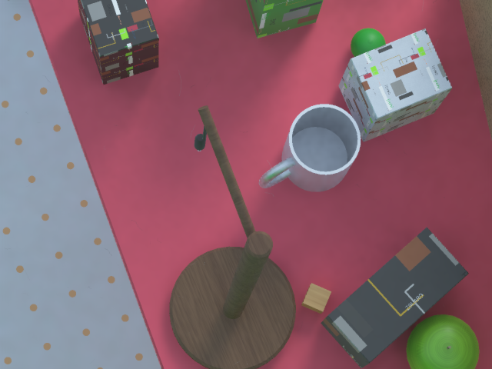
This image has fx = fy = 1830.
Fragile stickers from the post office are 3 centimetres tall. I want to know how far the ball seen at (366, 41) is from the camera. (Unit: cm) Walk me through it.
Real size ≈ 3.3 cm
Opposite edges: (351, 46), (381, 34)
Size in the image = √((381 - 351)² + (46 - 34)²) = 32 px
Depth = focal length × real size / size in the image = 1830 × 3.3 / 32 = 188.7 cm
